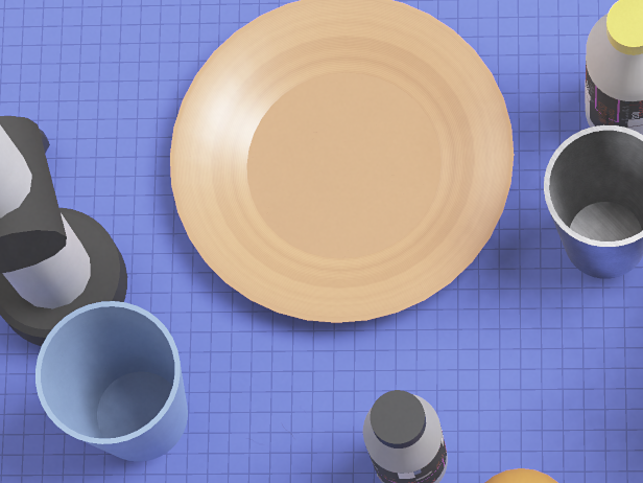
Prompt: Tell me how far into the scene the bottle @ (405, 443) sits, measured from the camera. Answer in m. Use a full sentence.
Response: Relative to the camera, the bottle @ (405, 443) sits at a depth of 1.4 metres.

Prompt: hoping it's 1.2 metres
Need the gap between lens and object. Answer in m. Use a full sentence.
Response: The distance from the camera to the bottle @ (405, 443) is 1.4 metres.

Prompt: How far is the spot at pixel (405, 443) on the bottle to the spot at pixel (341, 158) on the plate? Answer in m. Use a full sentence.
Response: The 3D distance between the spot at pixel (405, 443) on the bottle and the spot at pixel (341, 158) on the plate comes to 0.2 metres.

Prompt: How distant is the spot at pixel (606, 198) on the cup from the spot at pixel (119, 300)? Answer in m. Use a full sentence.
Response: Taking depth into account, the spot at pixel (606, 198) on the cup and the spot at pixel (119, 300) are 0.3 metres apart.

